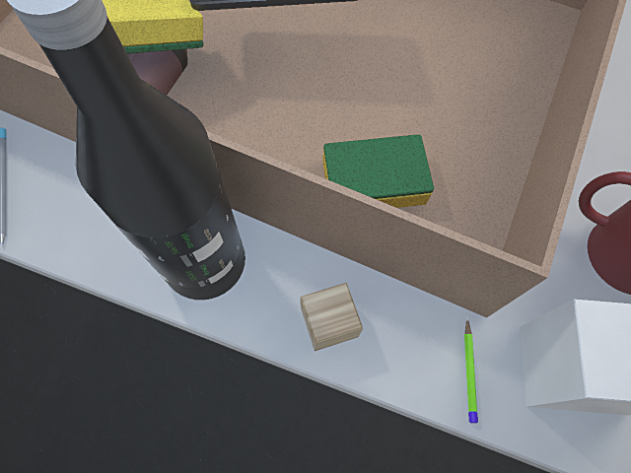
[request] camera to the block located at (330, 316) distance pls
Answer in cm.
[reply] 39.9
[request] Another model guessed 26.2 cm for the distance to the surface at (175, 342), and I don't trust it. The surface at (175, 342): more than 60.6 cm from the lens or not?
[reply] Yes
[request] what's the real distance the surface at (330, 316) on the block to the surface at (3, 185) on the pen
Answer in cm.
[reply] 33.9
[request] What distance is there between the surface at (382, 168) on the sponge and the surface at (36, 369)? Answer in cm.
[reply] 102
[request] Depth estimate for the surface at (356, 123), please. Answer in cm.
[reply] 51.4
